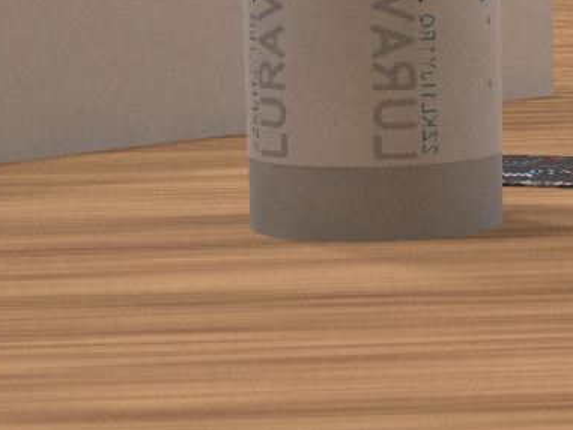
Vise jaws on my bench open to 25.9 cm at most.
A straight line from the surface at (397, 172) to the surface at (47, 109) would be 19 cm long.
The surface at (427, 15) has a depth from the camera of 48.3 cm.
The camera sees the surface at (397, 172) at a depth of 48.6 cm.
